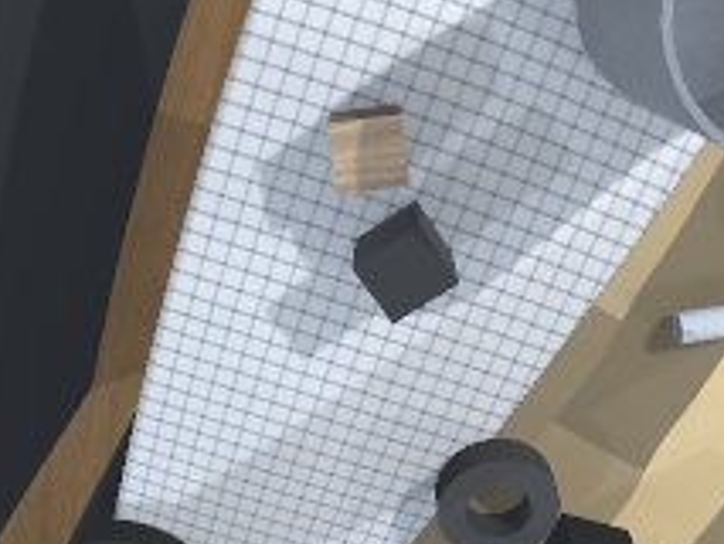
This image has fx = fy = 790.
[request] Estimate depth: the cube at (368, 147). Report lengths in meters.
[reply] I'd say 0.29 meters.
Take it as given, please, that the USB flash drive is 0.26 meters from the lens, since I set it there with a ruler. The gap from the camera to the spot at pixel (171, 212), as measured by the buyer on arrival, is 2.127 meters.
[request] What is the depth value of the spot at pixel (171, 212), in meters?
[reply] 2.127 meters.
